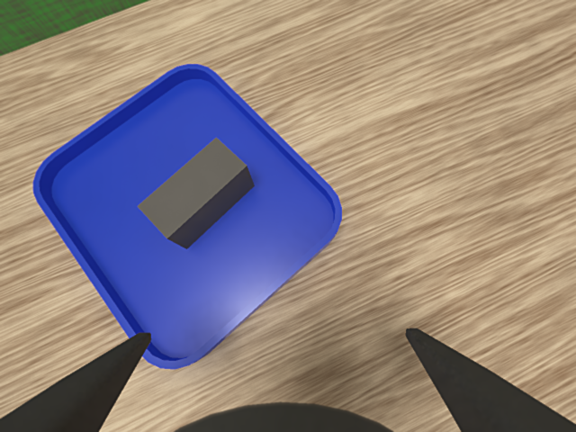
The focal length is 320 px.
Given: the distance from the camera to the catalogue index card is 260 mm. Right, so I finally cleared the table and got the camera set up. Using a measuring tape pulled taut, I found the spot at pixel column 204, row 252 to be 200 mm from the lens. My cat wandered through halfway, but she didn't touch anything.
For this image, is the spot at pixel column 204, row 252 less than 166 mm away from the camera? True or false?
false
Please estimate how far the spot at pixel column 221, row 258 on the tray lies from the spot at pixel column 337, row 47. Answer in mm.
about 183 mm
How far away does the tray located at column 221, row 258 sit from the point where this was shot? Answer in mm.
about 198 mm
